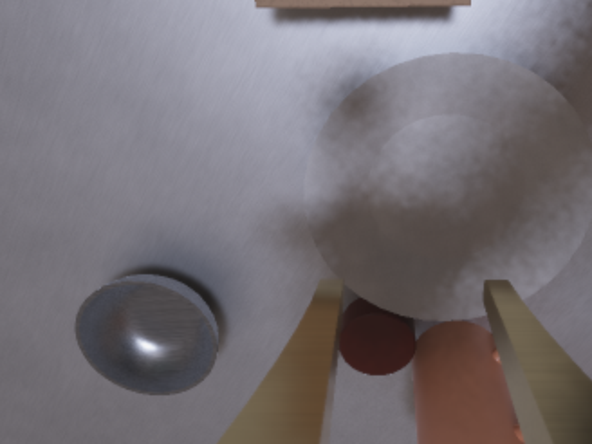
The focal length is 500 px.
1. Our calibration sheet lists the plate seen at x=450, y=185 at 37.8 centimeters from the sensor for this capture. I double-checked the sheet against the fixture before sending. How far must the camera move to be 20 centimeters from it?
17.8 centimeters.
